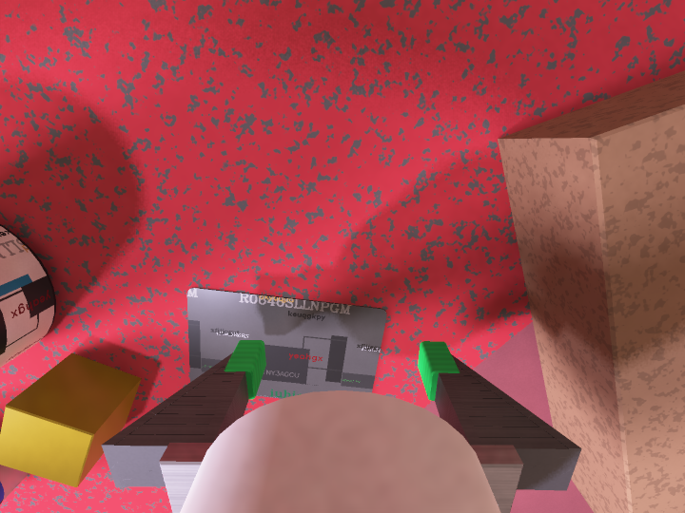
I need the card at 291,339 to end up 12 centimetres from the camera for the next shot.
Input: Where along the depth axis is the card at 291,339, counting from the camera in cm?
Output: 14.6 centimetres.
